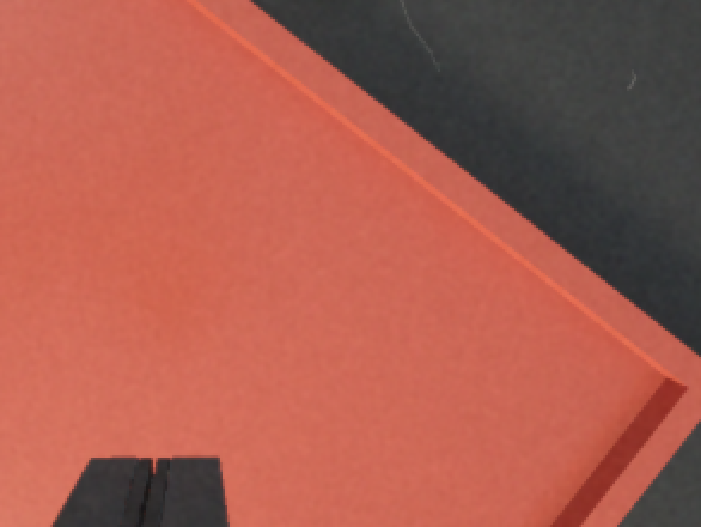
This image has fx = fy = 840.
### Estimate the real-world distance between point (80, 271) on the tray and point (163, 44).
Approximately 6.2 centimetres

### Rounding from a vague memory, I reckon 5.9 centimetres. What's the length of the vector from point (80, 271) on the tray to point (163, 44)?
Approximately 6.2 centimetres

